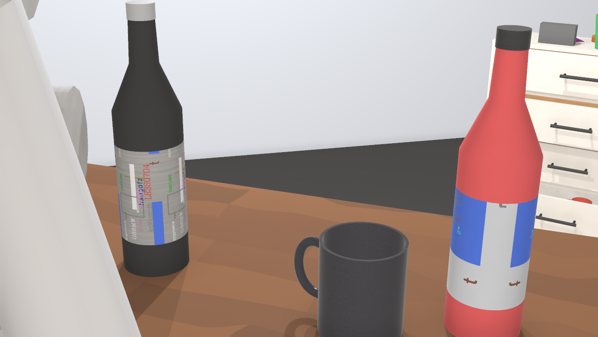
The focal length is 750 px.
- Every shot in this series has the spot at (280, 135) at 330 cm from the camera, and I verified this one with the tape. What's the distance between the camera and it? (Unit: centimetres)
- 330 cm
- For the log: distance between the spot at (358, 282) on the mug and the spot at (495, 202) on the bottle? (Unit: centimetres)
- around 12.4 cm
